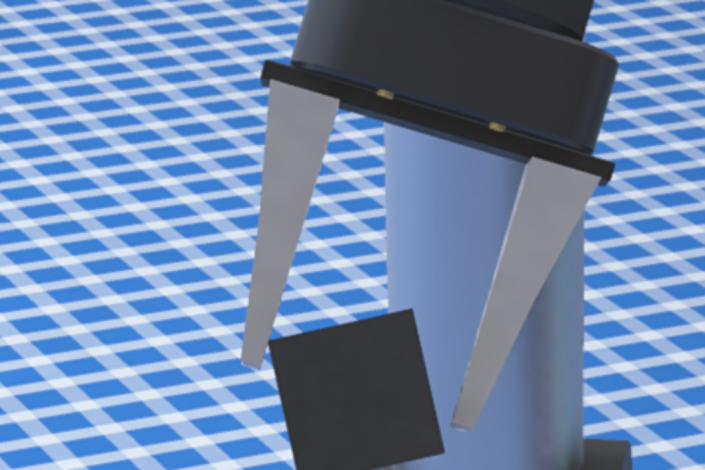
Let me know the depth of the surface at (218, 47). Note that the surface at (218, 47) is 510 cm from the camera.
510 cm
